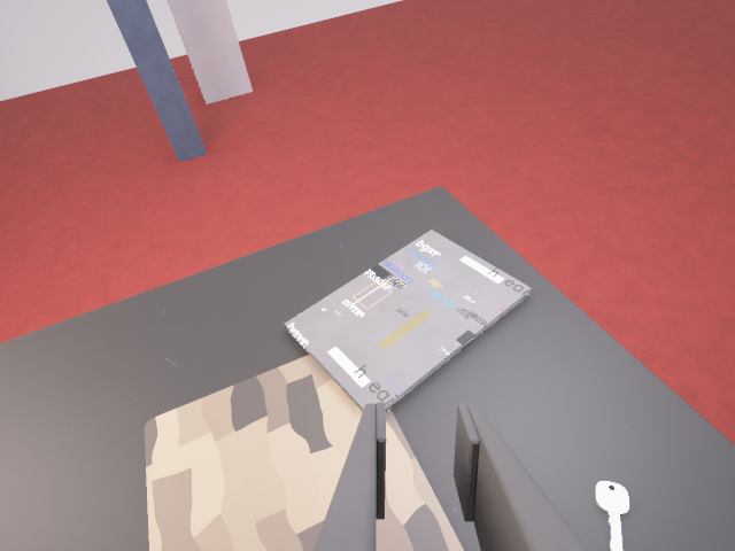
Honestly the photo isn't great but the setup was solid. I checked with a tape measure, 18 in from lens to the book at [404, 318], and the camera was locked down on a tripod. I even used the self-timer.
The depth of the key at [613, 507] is 12.5 in.
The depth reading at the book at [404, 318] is 18 in.
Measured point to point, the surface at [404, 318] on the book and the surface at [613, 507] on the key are 9 in apart.
